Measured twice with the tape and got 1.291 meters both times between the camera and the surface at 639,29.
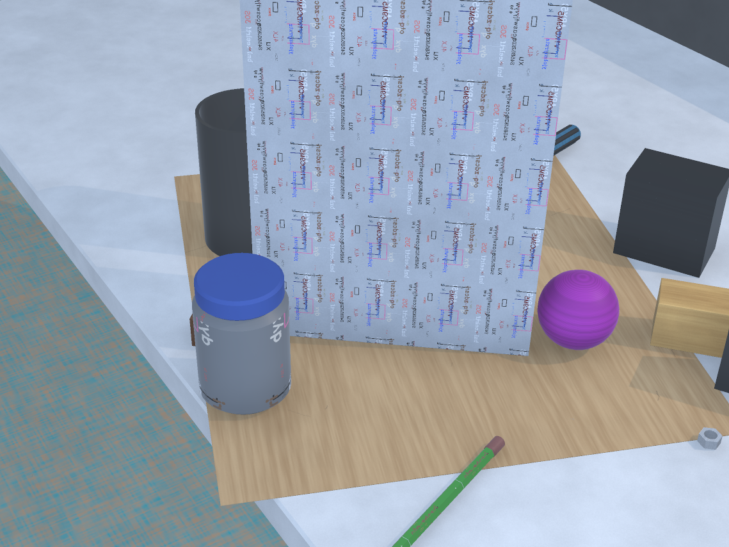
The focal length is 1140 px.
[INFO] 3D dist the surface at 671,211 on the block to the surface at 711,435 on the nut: 0.201 meters
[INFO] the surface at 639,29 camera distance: 1.291 meters
